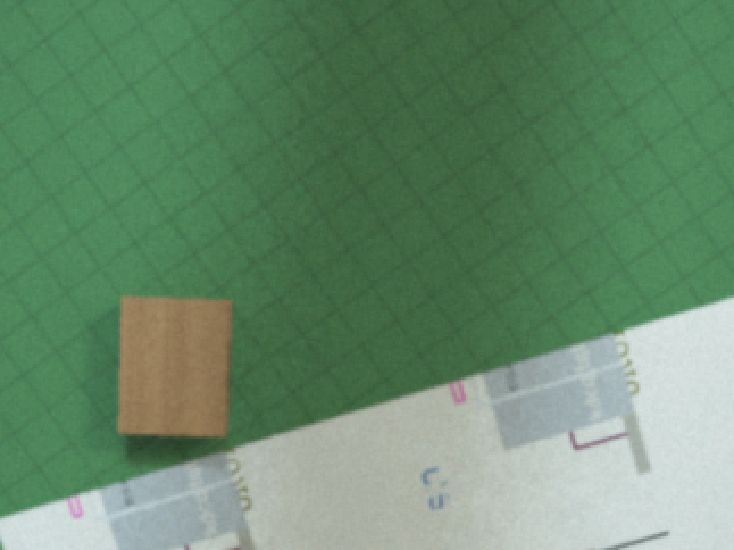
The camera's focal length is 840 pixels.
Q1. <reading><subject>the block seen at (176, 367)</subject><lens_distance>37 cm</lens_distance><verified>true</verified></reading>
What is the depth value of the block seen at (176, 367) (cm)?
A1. 37 cm

